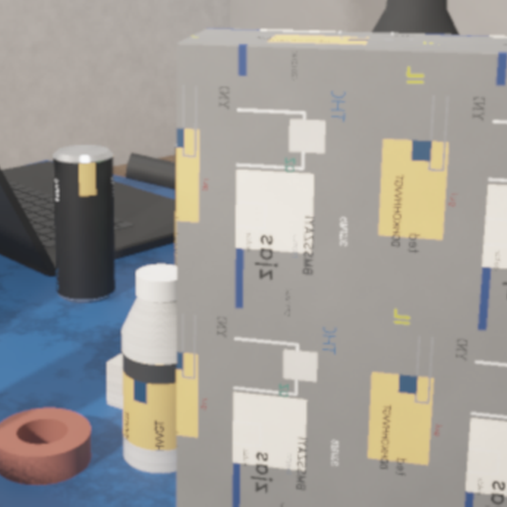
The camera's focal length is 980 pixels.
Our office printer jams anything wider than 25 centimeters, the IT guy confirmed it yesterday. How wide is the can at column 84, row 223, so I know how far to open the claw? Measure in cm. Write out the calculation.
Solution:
Depth ≈ 86.1 cm
Edges: (55, 224), (114, 223)
Span in pixels = √((114 − 55)² + (224 − 223)²) = 59 px
Real span = depth × span in pixels / focal length = 86.1 × 59 / 980 = 5.2 cm
